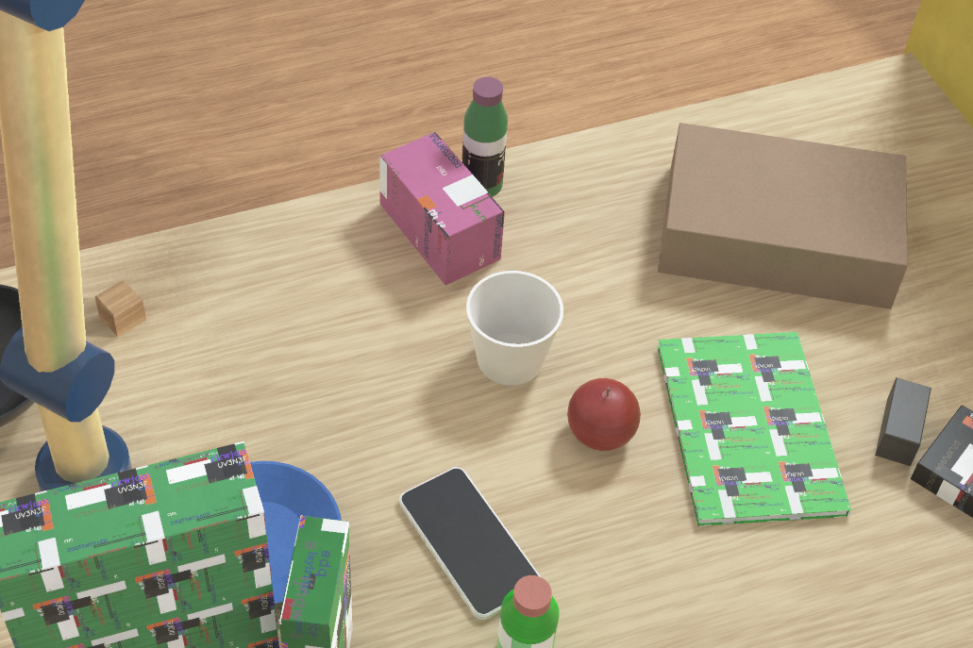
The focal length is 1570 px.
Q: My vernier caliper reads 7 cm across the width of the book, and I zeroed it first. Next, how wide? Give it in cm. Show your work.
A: Actual size = 7.0 cm (your figure)
No estimate is needed, so the answer is 7.0 cm.
